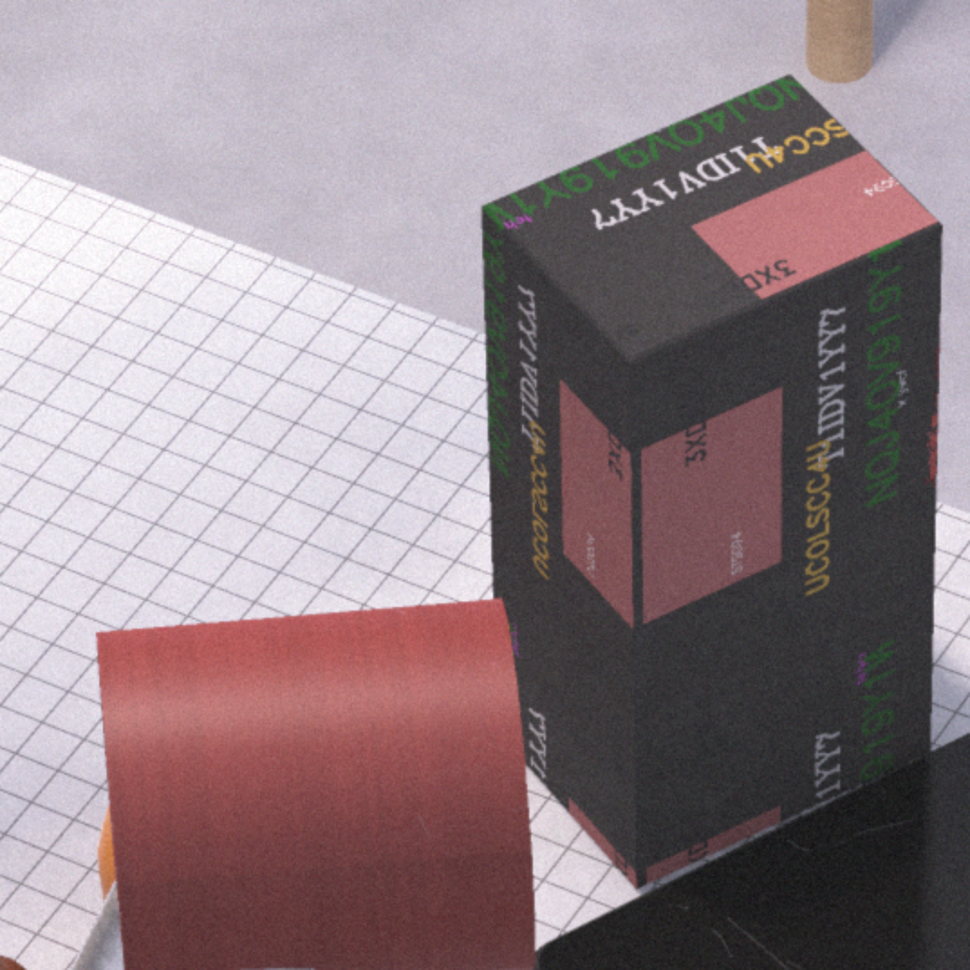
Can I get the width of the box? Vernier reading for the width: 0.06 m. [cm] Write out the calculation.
Real span ≈ 6.0 cm (your figure)
There's nothing to calculate: the width is 6.0 cm.
